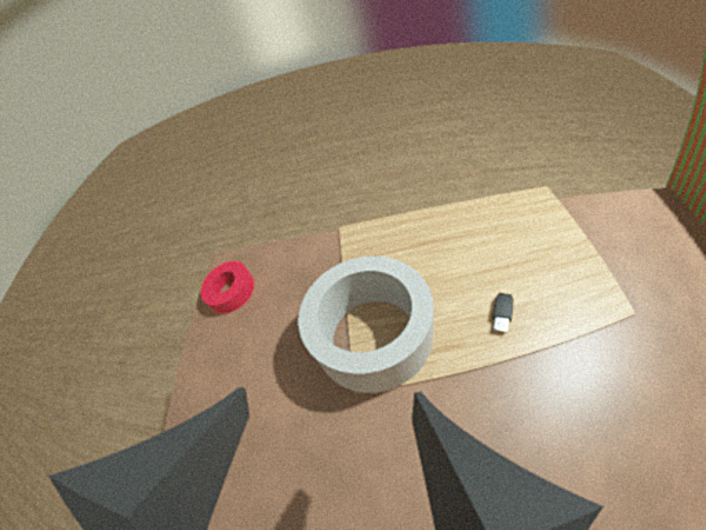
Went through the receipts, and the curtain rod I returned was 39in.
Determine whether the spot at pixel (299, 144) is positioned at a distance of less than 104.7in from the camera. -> yes
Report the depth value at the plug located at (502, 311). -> 10in
